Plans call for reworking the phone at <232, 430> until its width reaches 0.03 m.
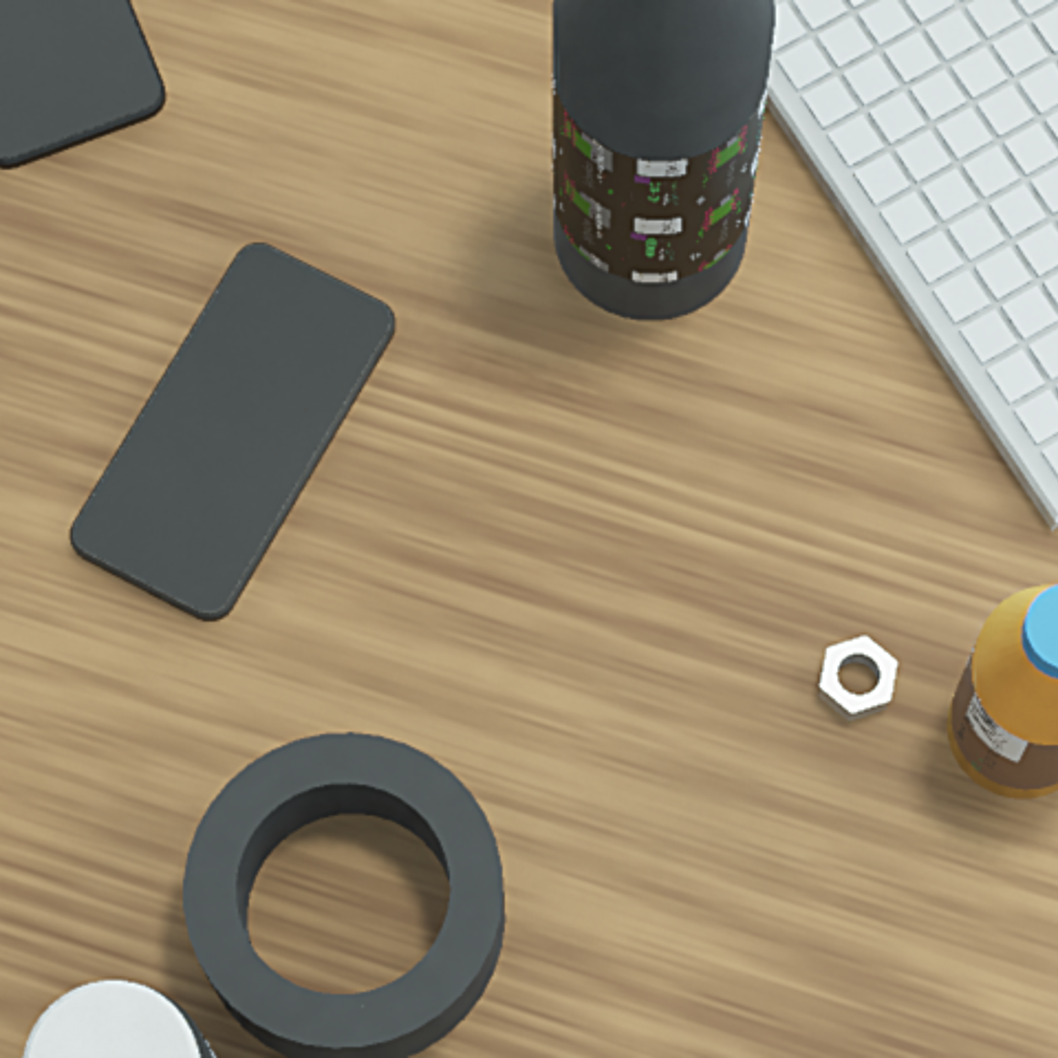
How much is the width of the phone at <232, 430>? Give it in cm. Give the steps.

Distance from the camera ~ 129.0 cm
Edge pixels: (156, 385), (310, 475)
Size in the image = sqrt((310 - 156)**2 + (475 - 385)**2) = 178 px
Focal length ~ 3380 px
Physical size = distance from the camera * size in the image / focal length = 129.0 * 178 / 3380 = 6.8 cm
